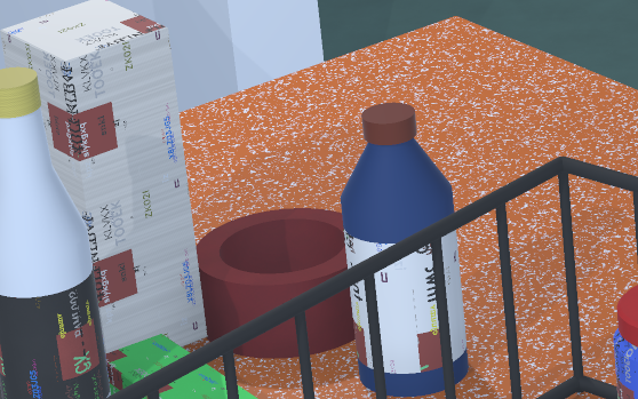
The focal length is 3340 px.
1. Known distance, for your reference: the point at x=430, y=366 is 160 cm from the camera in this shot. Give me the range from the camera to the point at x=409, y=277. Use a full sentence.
The depth of the point at x=409, y=277 is 158 cm.
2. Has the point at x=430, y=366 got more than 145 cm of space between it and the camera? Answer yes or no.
Yes
